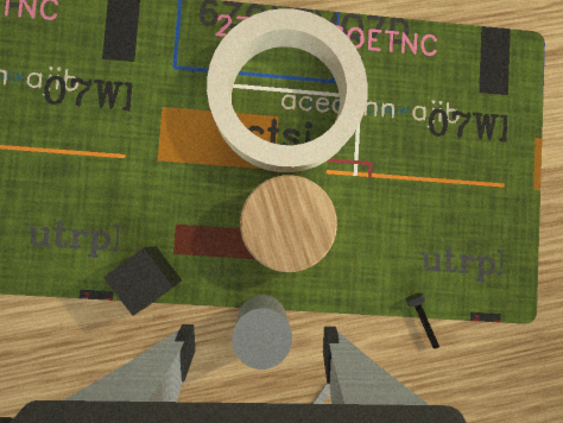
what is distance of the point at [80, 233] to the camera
26.9 centimeters.
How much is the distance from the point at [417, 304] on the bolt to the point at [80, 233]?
23 centimeters.
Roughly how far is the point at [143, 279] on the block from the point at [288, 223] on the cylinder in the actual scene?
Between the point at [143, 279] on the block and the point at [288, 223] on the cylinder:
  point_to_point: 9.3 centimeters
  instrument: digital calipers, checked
9.3 centimeters.
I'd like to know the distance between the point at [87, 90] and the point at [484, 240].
29.3 centimeters.
